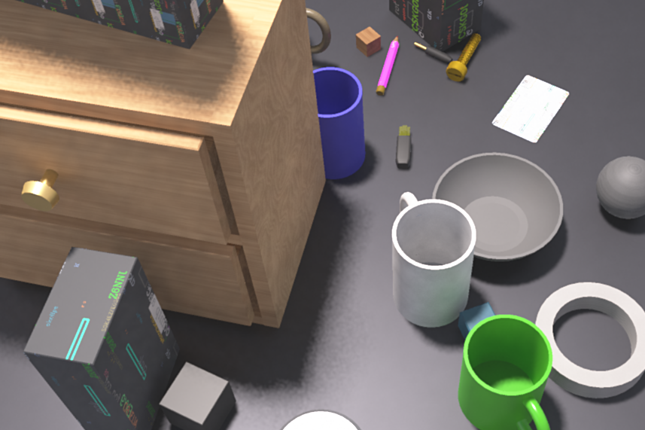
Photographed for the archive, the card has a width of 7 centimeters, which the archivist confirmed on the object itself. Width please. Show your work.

Actual span ~ 7.0 cm (as stated)
There's nothing to calculate: the width is 7.0 cm.
